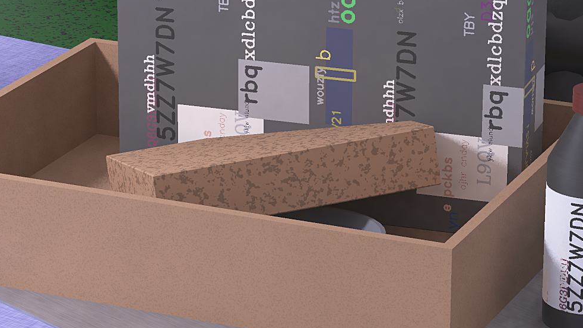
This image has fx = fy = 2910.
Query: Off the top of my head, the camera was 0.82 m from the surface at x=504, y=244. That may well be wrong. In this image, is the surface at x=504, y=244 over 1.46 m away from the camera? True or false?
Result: true
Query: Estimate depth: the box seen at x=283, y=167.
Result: about 1.9 m
